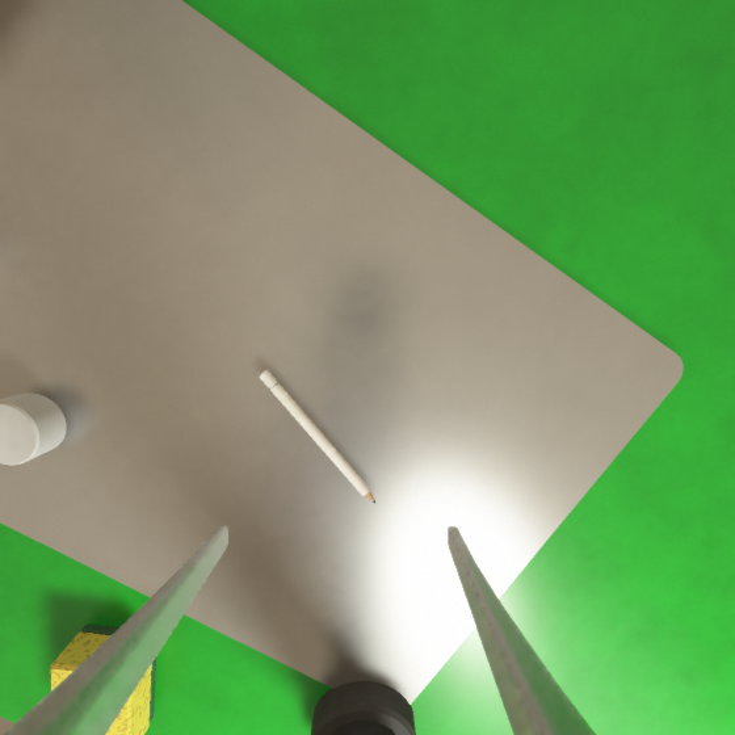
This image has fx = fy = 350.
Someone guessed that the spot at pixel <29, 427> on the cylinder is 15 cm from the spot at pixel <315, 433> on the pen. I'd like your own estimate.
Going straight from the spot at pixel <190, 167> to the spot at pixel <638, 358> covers 33 cm.
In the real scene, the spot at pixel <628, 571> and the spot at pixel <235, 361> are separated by 35 cm, point to point.
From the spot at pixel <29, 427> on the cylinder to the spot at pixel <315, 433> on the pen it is 19 cm.
